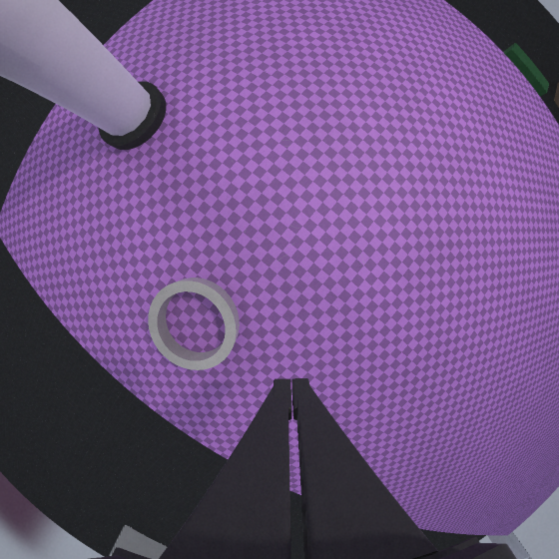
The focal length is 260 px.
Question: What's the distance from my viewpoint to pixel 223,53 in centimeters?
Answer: It's roughly 23.9 centimetres from the lens.

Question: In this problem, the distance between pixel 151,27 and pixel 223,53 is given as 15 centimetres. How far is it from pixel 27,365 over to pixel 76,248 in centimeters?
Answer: I get 178.5 centimetres.

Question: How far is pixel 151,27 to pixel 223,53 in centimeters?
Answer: The stated value is 15 centimetres.

